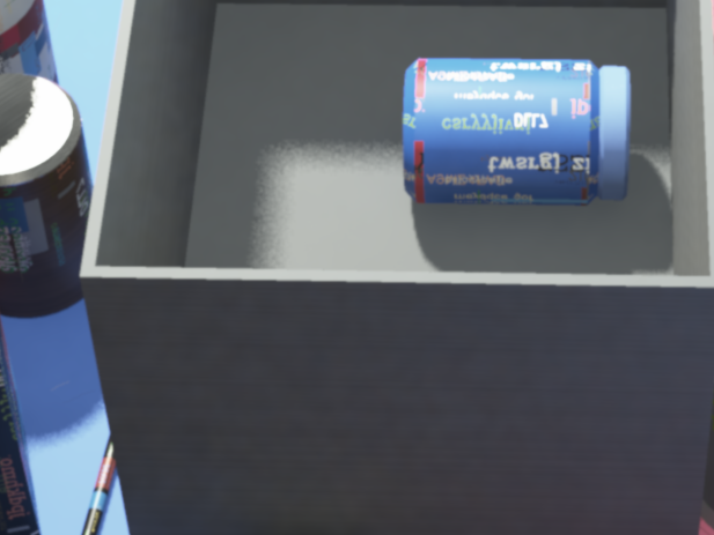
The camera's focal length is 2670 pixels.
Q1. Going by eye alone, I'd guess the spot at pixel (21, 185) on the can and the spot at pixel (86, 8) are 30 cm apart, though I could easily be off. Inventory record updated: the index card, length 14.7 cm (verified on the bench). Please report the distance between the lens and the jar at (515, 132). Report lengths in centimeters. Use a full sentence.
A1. Seen from the camera, the jar at (515, 132) lies at a depth of 132.8 cm.

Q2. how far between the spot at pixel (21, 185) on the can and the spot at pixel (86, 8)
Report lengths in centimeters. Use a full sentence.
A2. As the crow flies, the spot at pixel (21, 185) on the can to the spot at pixel (86, 8) is 24.6 cm.

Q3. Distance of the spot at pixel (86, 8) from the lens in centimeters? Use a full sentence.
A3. Seen from the camera, the spot at pixel (86, 8) lies at a depth of 149.1 cm.

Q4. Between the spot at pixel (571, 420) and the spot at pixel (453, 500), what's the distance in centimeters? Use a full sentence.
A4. A straight line from the spot at pixel (571, 420) to the spot at pixel (453, 500) would be 8.1 cm long.

